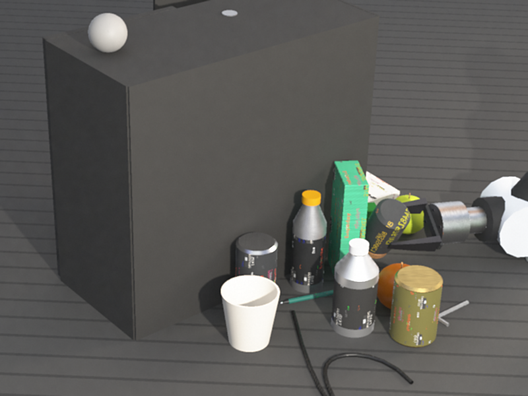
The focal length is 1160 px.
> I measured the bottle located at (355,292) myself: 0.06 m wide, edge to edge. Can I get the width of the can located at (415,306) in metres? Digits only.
0.06
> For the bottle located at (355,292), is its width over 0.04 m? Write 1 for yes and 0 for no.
1
